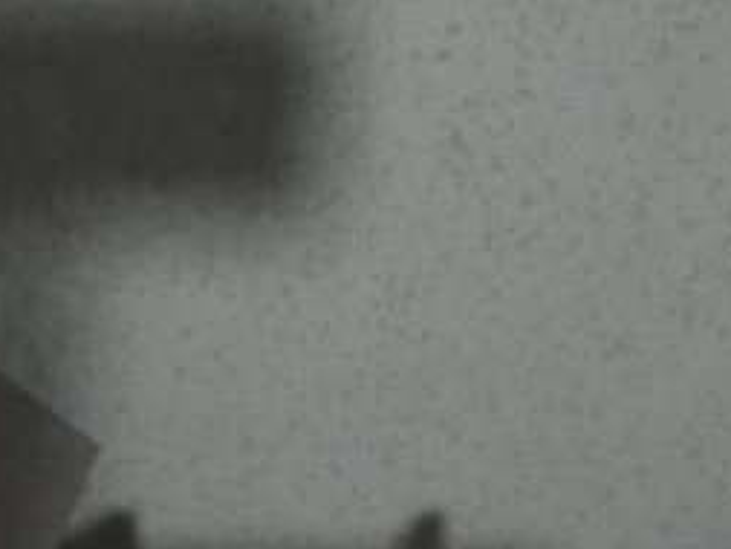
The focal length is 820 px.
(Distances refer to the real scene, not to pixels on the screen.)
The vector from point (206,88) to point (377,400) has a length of 2.5 inches.
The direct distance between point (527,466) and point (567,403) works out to 0.6 inches.
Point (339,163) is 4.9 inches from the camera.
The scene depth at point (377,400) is 5.6 inches.
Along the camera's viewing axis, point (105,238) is 5 inches out.
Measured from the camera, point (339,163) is 4.9 inches away.
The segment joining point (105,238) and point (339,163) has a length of 1.5 inches.
